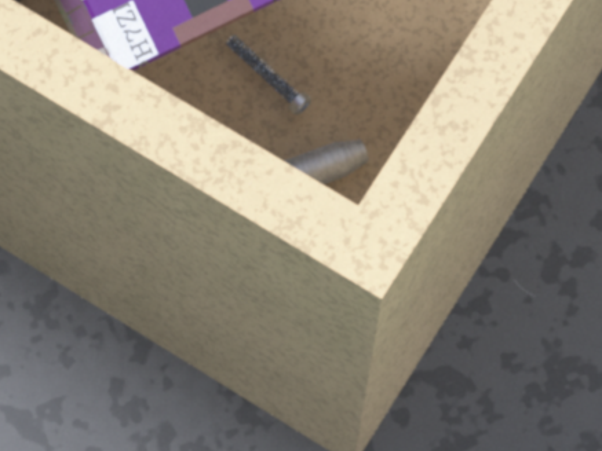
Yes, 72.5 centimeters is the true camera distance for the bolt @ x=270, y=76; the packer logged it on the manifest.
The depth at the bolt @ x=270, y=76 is 72.5 centimeters.
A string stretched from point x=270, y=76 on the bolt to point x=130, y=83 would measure 24.2 centimeters.
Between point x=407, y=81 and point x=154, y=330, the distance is 13.5 centimeters.
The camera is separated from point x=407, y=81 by 73.1 centimeters.
